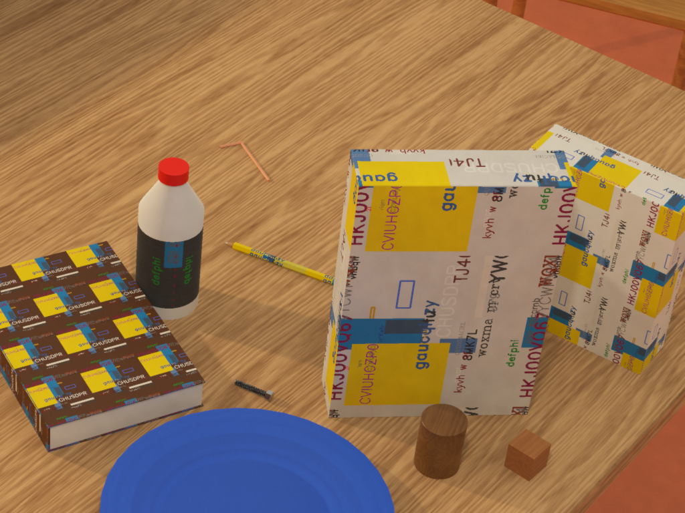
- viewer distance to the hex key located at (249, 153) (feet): 7
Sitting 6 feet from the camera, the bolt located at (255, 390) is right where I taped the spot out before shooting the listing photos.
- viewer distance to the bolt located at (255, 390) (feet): 6
